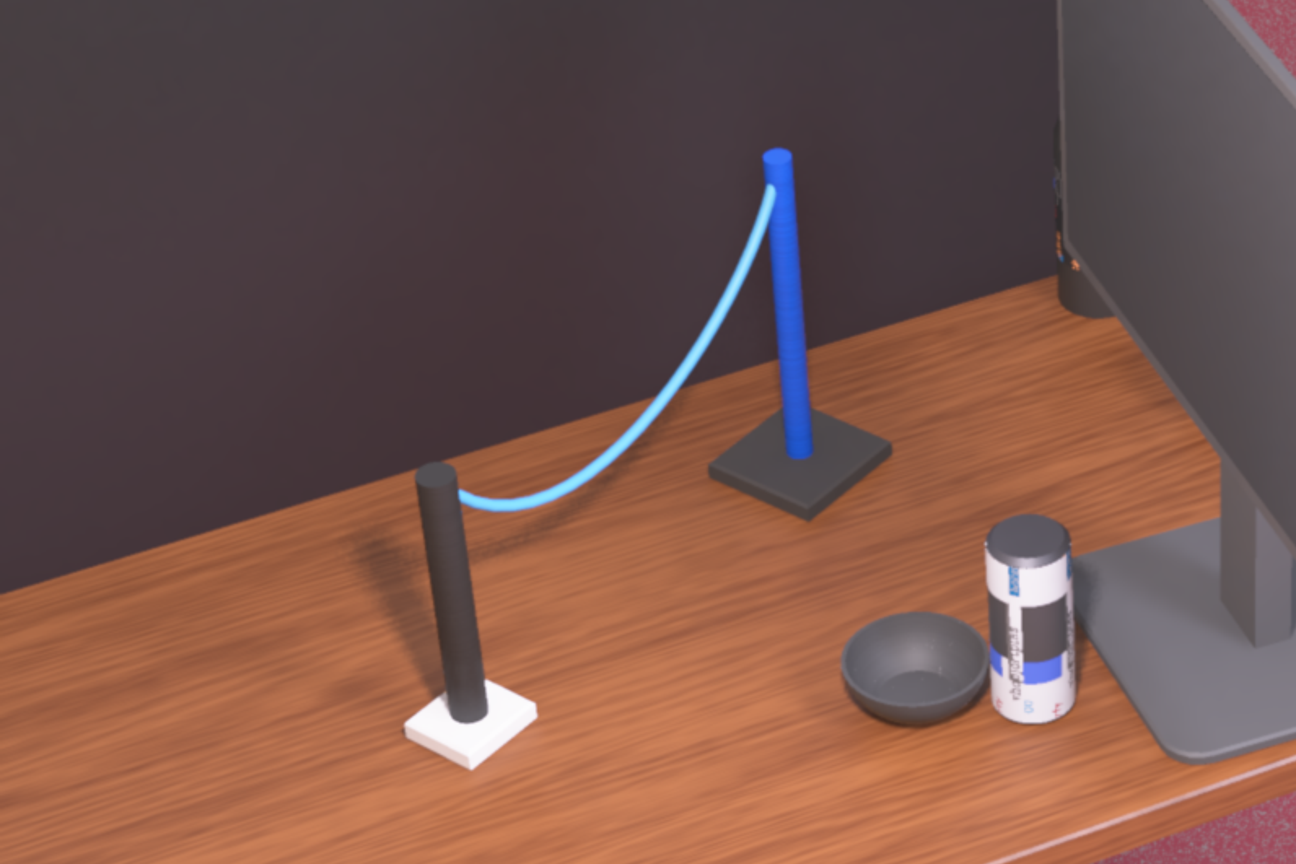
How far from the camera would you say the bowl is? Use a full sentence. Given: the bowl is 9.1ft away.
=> The bowl is at a depth of 9.1ft.
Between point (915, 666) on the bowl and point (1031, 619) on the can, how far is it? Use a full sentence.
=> The vector from point (1031, 619) on the can to point (915, 666) on the bowl has a length of 0.4ft.
